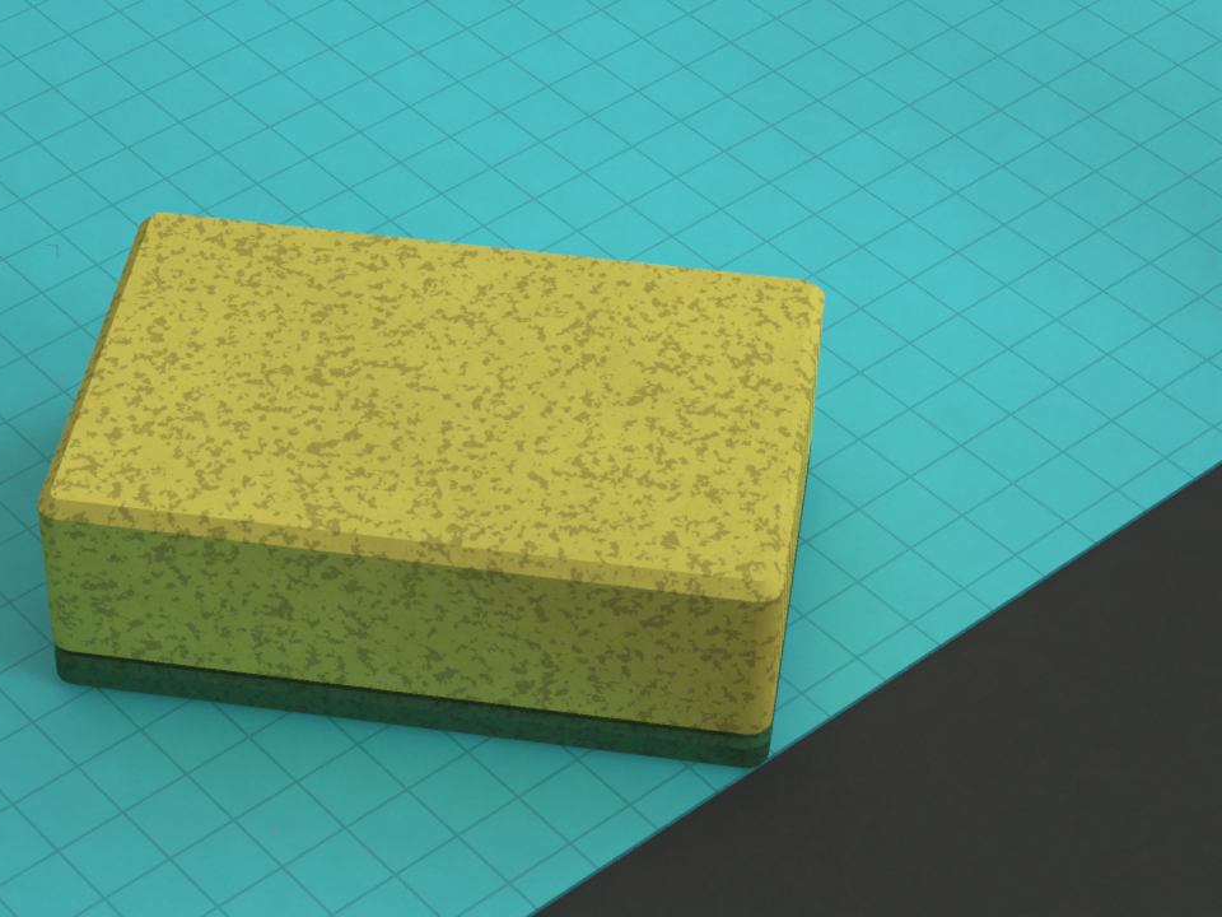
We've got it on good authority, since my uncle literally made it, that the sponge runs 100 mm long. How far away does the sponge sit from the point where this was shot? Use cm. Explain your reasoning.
Actual size = 10.0 cm (given)
Opposite edges: (62, 435), (800, 527)
Size in the image = √((800 - 62)² + (527 - 435)²) = 744 px
Focal length ≈ 3490 px
Depth = focal length × actual size / size in the image = 3490 × 10.0 / 744 = 46.9 cm
